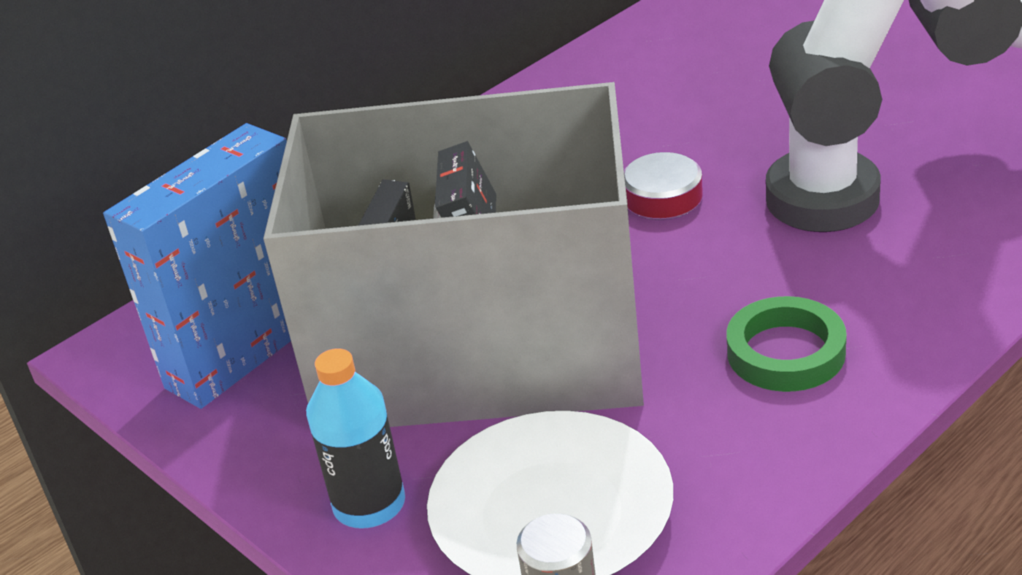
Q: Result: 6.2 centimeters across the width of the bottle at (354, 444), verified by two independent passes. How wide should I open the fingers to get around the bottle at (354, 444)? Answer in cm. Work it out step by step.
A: Real size = 6.2 cm (from the question)
So the width is 6.2 cm.
